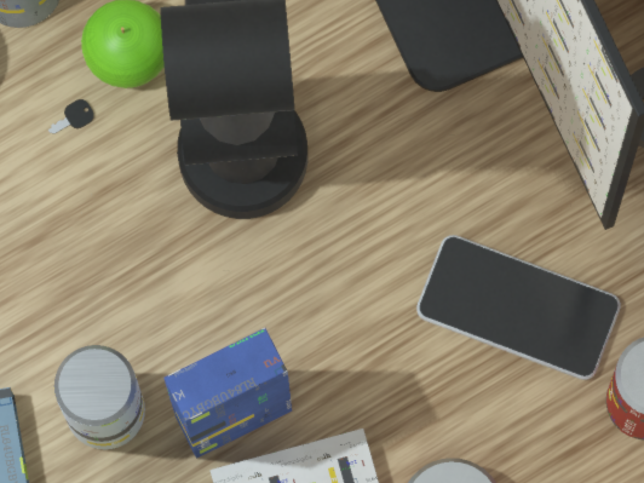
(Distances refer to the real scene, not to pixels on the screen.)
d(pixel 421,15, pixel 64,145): 0.32 meters
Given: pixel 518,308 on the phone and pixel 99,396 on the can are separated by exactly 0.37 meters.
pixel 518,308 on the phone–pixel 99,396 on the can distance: 0.37 meters
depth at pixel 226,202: 2.93 meters
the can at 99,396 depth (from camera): 2.81 meters
